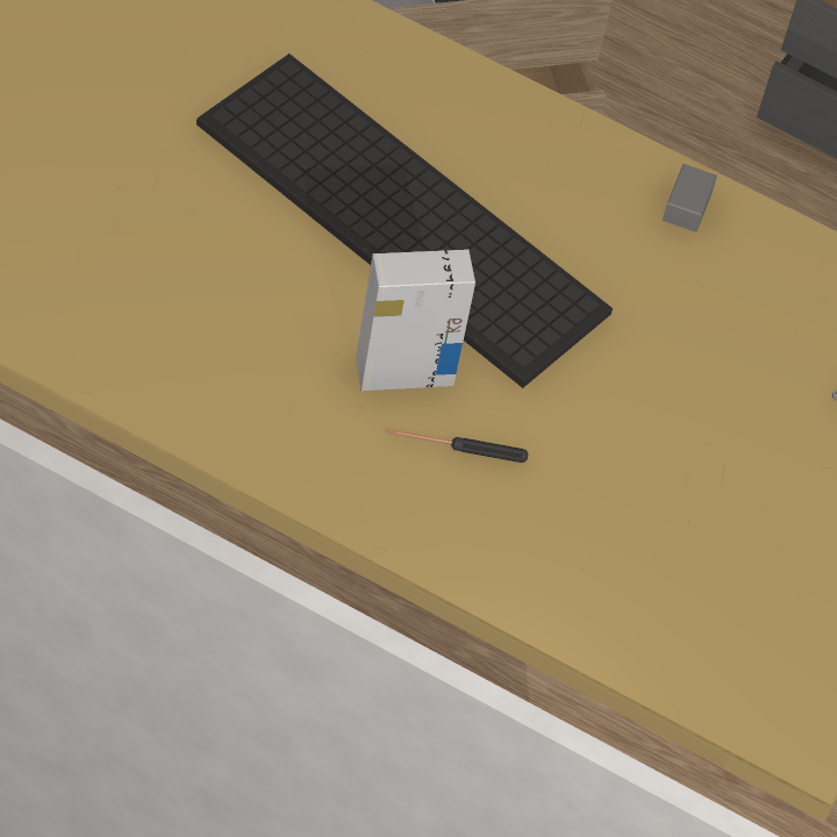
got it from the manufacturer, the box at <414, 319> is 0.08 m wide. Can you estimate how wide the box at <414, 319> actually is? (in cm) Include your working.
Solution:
True span = 8.0 cm (from the question)
No estimate is needed, so the answer is 8.0 cm.
